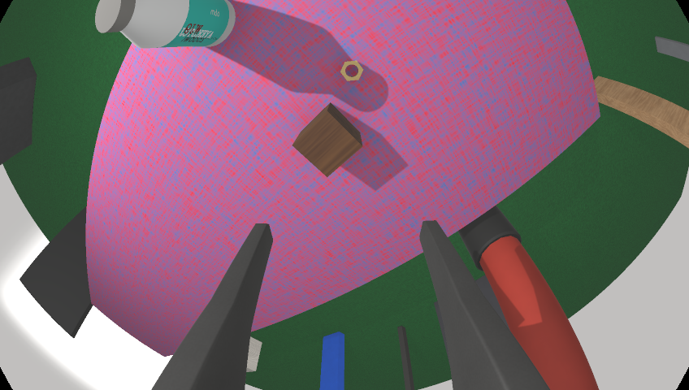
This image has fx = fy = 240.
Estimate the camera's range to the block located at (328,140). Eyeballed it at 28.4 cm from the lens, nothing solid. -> ~20.8 cm
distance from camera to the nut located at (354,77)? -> ~21 cm
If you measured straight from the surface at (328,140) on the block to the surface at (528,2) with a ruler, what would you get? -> ~29.3 cm
